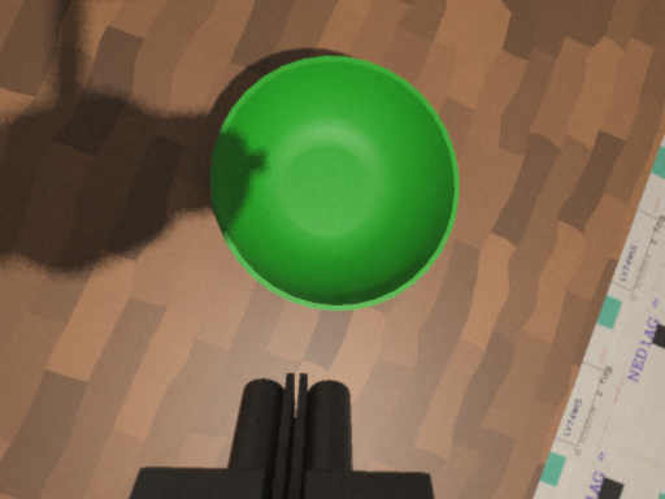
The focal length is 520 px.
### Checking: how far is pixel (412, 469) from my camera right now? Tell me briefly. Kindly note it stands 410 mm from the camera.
410 mm from the camera.

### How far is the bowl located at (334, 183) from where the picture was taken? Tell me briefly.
Depth: 392 mm.

